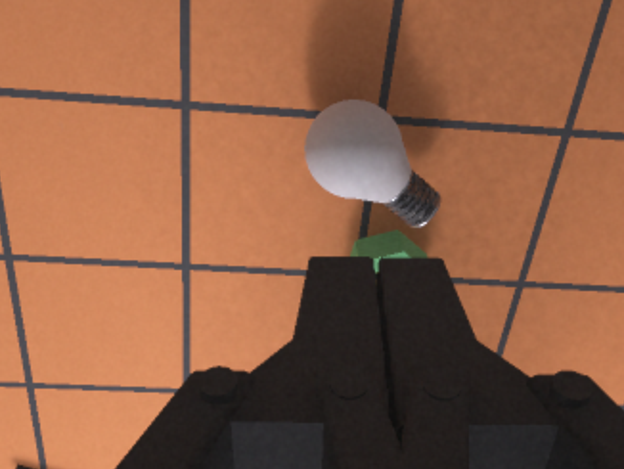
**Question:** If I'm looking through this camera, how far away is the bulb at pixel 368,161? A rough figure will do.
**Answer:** approximately 19 cm

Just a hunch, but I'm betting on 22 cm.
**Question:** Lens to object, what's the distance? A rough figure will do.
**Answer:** approximately 19 cm

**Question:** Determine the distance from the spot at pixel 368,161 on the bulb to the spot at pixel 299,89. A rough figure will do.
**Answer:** approximately 3 cm

